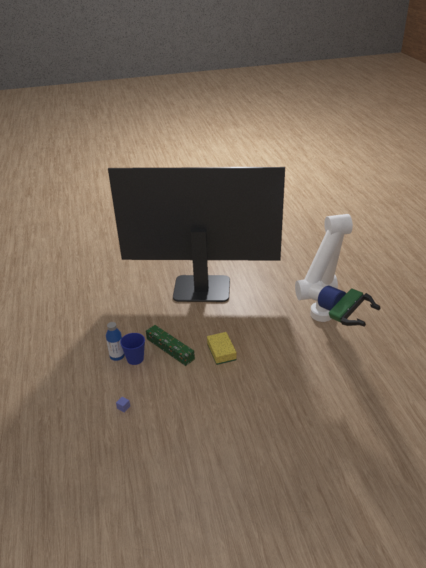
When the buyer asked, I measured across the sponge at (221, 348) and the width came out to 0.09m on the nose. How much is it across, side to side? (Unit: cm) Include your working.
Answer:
Actual size = 9.0 cm (as stated)
Answer: 9.0 cm
